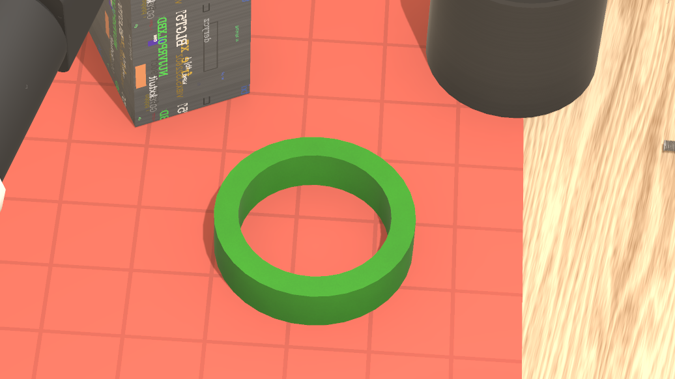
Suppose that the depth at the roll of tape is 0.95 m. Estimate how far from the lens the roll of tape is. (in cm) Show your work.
Depth = 95.0 cm (given)
So the depth is 95.0 cm.
